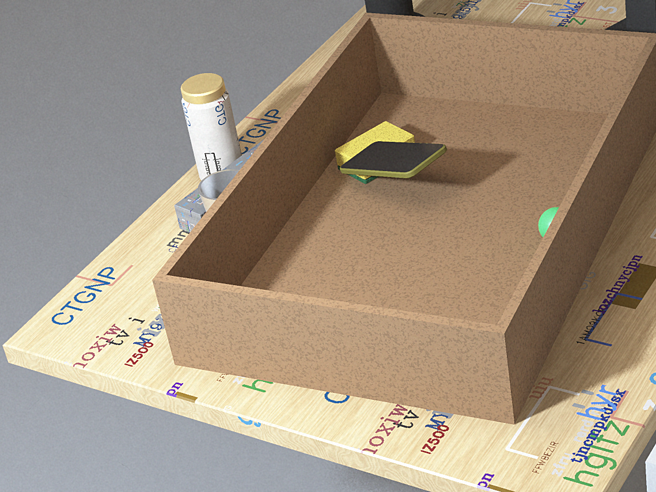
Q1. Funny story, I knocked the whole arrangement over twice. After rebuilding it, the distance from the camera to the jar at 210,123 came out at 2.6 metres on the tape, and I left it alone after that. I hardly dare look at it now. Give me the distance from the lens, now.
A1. 2.6 metres

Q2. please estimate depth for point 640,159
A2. about 2.5 metres

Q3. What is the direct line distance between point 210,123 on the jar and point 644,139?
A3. about 0.7 metres

